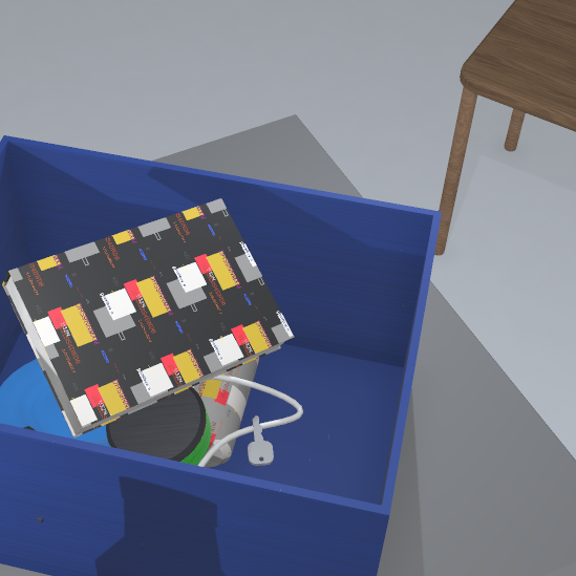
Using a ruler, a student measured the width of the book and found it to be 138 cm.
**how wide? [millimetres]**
Roughly 138 millimetres. The 138 cm figure must have the wrong number or unit.

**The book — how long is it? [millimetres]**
200 millimetres

